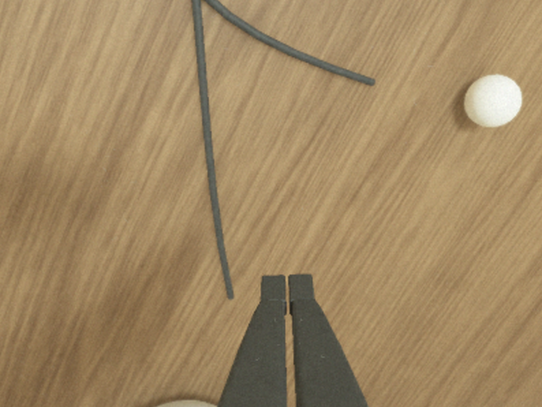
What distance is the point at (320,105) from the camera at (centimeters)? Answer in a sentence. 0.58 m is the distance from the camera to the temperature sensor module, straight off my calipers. It's 31.8 cm away.
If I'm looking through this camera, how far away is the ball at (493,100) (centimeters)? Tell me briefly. 32 cm.
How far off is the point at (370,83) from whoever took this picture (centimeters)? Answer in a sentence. It's about 31.6 cm away.
